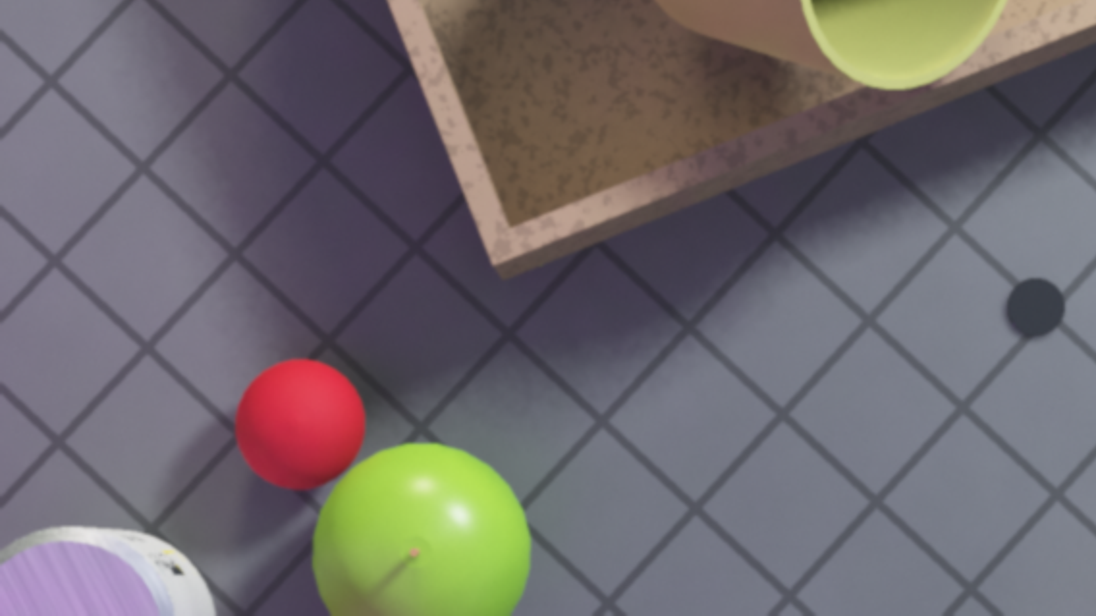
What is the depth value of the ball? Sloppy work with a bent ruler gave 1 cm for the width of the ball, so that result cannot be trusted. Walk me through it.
Actual span ≈ 4.1 cm
Edge pixels: (236, 423), (363, 423)
Span in pixels = 363 − 236 = 127 px
Focal length ≈ 4560 px
Depth = focal length × actual span ÷ span in pixels = 4560 × 4.1 ÷ 127 = 147.2 cm
